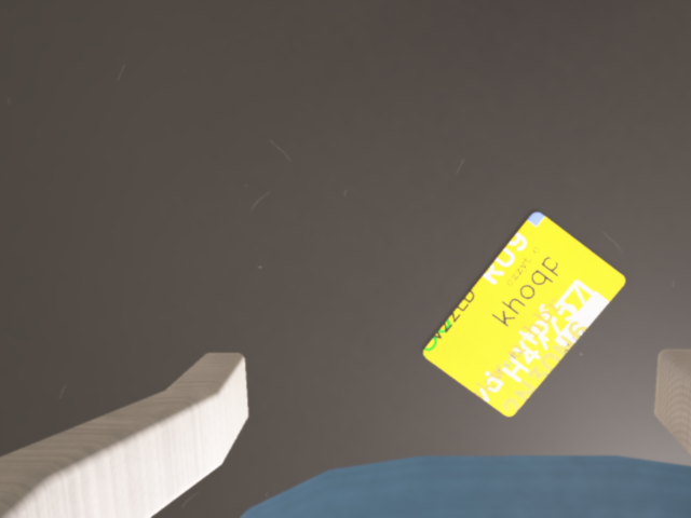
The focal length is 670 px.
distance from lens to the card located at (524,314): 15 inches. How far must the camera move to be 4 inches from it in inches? 11 inches
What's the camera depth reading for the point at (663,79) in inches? About 13.8 inches
